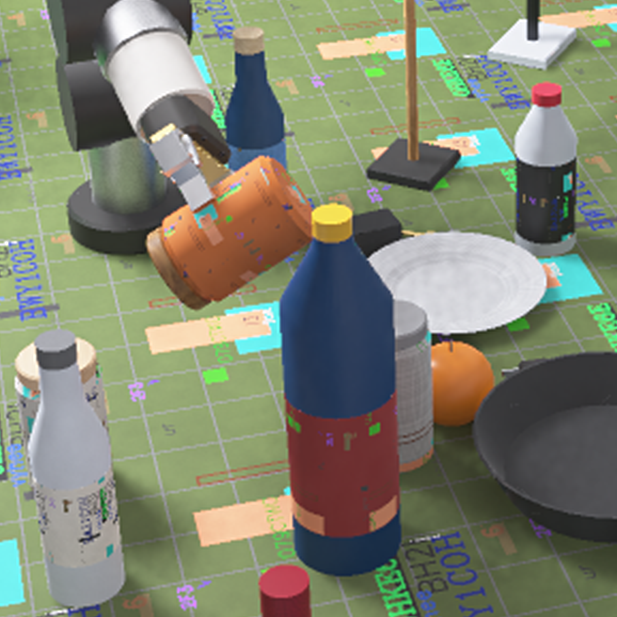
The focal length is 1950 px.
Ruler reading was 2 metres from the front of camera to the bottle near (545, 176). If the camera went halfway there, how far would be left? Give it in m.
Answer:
1 metre
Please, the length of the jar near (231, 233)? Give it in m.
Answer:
0.13 metres
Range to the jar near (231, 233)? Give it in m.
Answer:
1.55 metres
